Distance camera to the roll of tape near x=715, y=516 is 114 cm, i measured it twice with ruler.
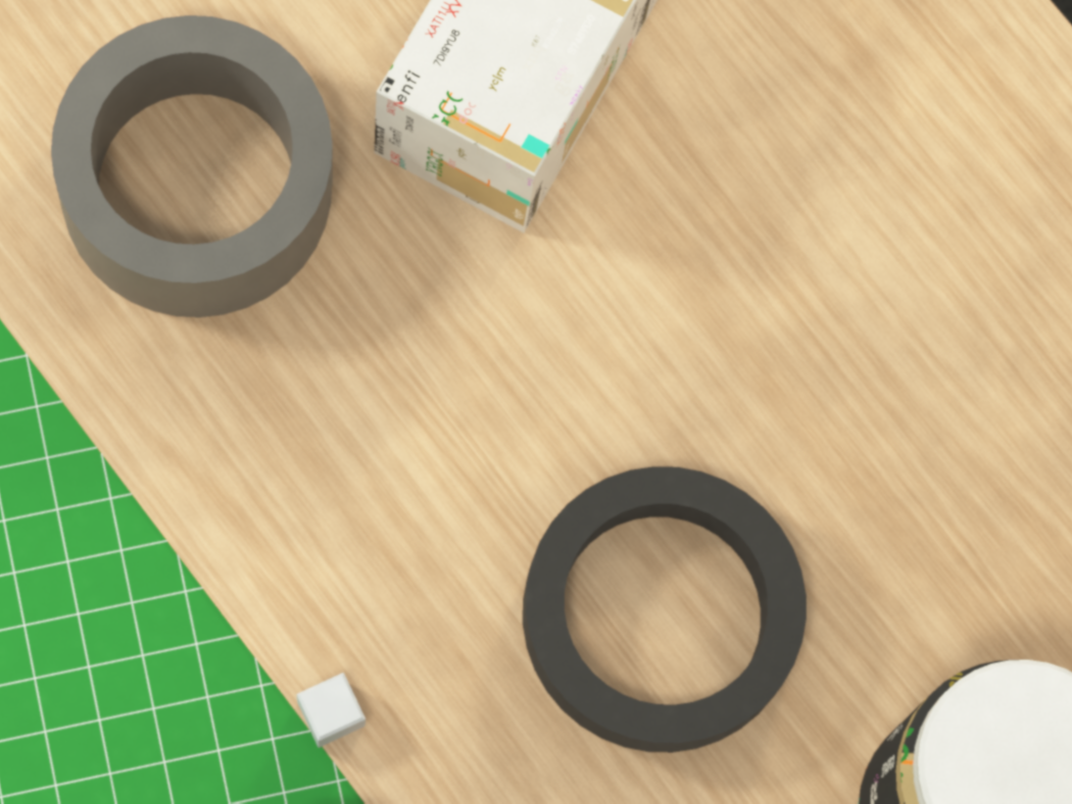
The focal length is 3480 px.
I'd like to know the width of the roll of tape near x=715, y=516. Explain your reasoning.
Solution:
Distance ≈ 114.0 cm (from the question)
Endpoints: (542, 536), (783, 681)
Size in pixels = √((783 − 542)² + (681 − 536)²) = 281 px
True size = distance × size in pixels ÷ focal length = 114.0 × 281 ÷ 3480 = 9.2 cm
